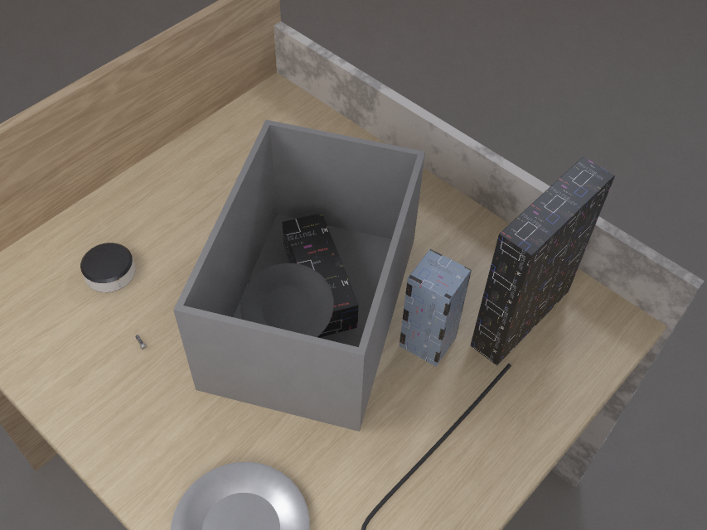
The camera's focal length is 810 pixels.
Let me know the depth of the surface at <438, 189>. about 59.2 inches
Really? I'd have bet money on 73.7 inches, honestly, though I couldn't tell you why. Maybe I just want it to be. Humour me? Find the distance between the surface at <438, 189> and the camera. about 59.2 inches
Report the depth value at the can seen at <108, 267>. about 52.6 inches
